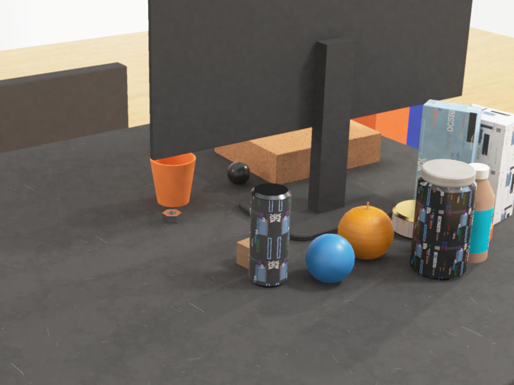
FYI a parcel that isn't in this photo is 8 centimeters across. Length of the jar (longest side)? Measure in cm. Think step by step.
Depth: about 130.1 cm
Edge pixels: (437, 280), (449, 159)
Size in the image = sqrt((449 - 437)^2 + (280 - 159)^2) = 122 px
Focal length: about 950 px
True size = depth * size in the image / focal length = 130.1 * 122 / 950 = 16.7 cm
